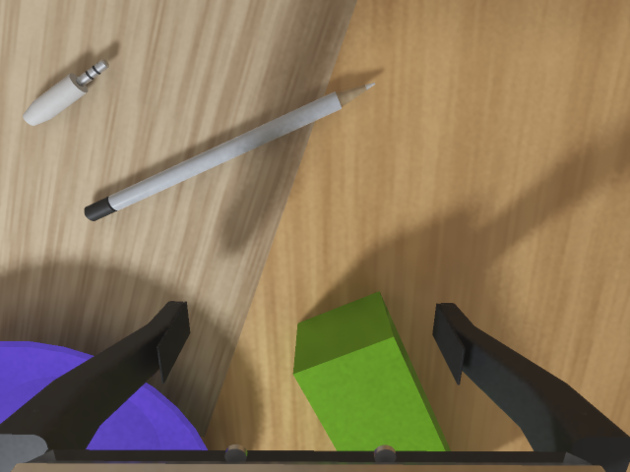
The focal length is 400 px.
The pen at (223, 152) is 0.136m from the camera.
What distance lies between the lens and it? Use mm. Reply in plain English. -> The range from the camera to the pen at (223, 152) is 136 mm.
